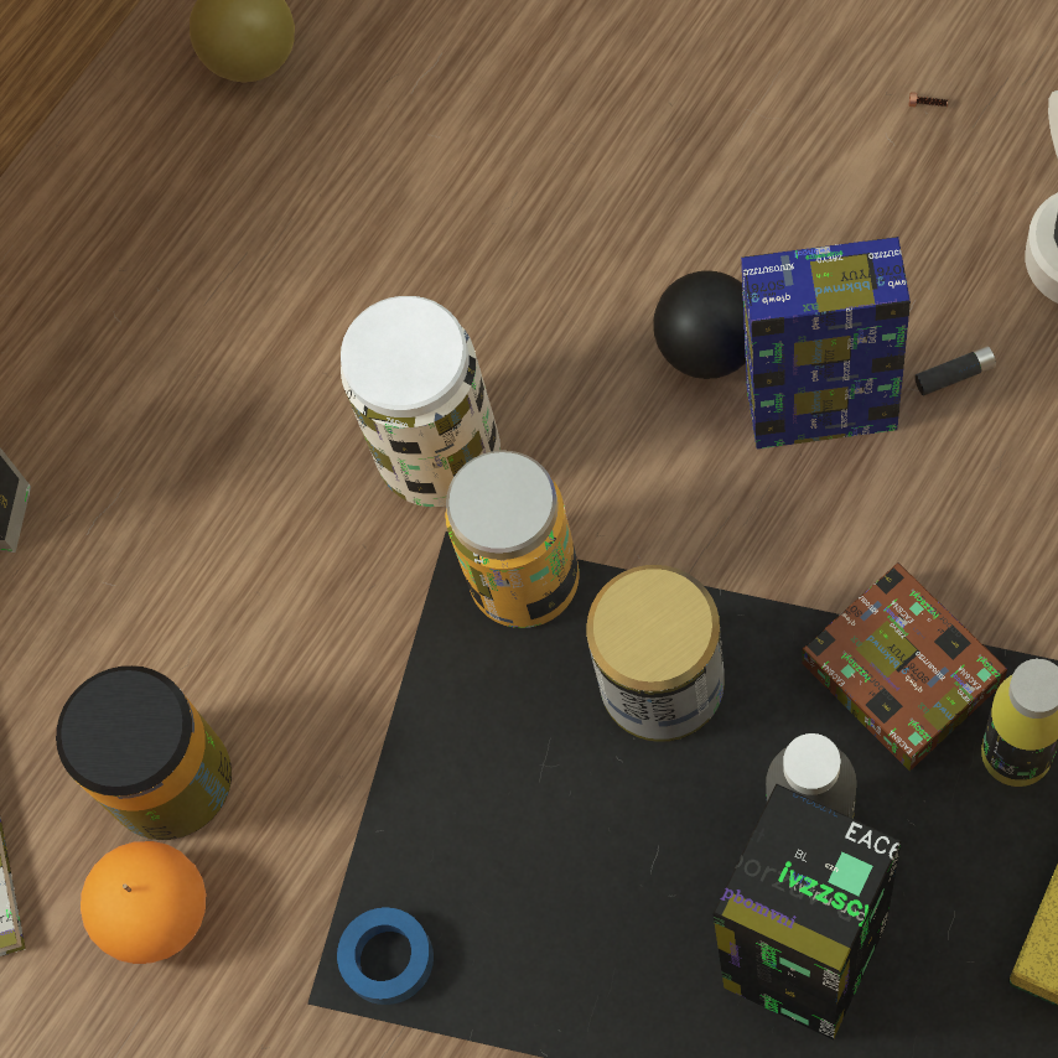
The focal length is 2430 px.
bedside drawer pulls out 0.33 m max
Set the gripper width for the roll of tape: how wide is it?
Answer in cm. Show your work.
Depth: about 137.1 cm
Edge pixels: (351, 922), (418, 989)
Apparent span = sqrt((418 - 351)^2 + (989 - 922)^2) = 95 px
Physical span = depth * apparent span / focal length = 137.1 * 95 / 2430 = 5.4 cm
